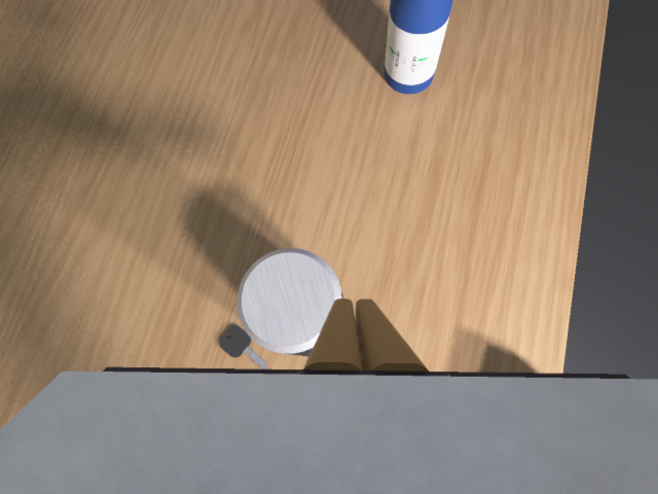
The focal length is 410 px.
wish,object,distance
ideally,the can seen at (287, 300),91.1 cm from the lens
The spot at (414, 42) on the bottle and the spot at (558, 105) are 16.6 cm apart.
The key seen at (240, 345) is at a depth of 36.5 cm.
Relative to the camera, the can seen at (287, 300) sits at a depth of 25.3 cm.
